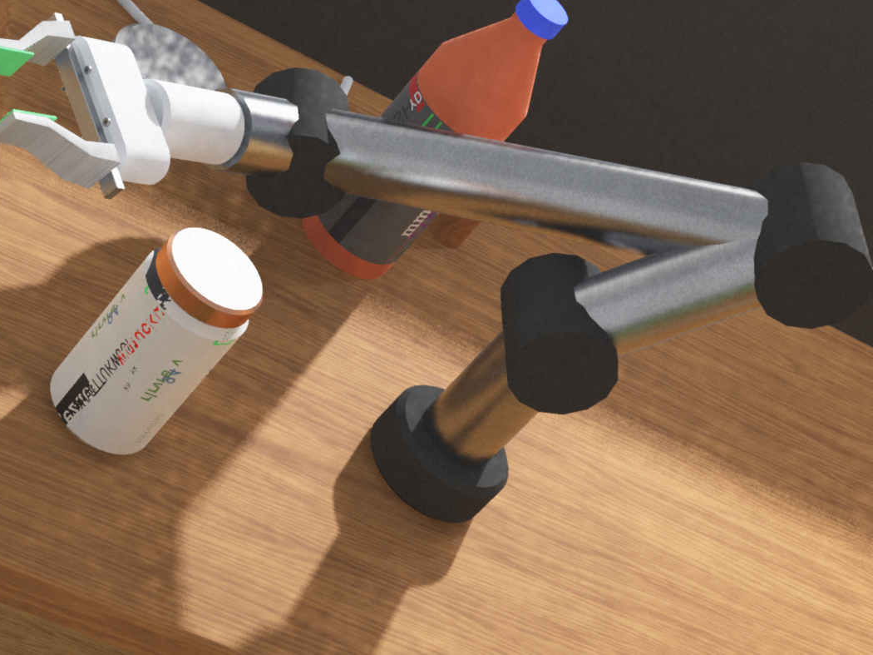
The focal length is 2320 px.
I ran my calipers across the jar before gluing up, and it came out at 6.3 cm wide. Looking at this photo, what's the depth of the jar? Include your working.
Real size ≈ 6.3 cm (your figure)
Opposite edges: (110, 302), (201, 380)
Apparent size = √((201 - 110)² + (380 - 302)²) = 120 px
Depth = focal length × real size / apparent size = 2320 × 6.3 / 120 = 121.8 cm
